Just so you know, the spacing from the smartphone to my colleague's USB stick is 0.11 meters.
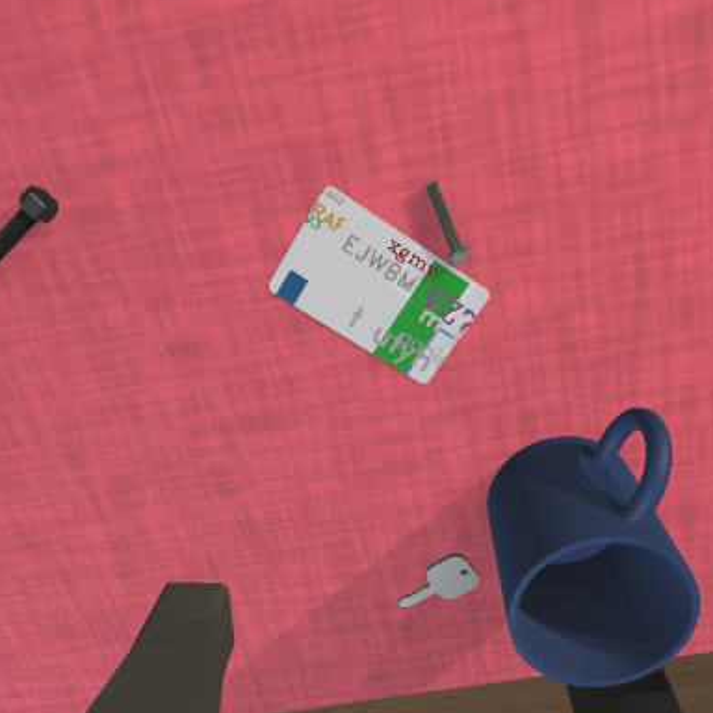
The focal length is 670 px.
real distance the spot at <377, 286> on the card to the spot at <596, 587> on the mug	0.183 meters.
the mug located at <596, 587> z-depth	0.318 meters.
